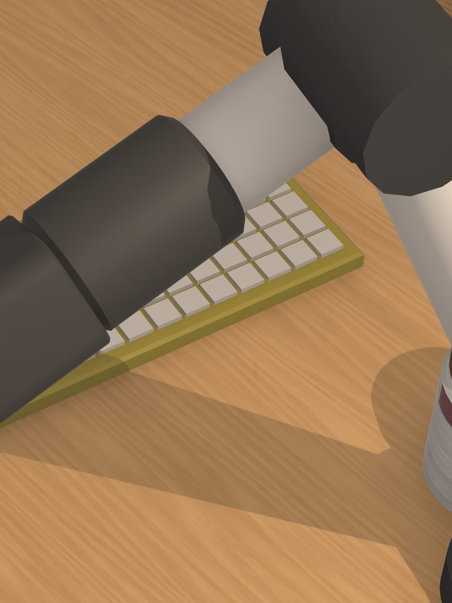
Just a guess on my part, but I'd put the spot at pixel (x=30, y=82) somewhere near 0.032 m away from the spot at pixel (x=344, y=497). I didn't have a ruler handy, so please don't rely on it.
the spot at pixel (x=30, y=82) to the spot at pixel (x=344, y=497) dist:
0.39 m
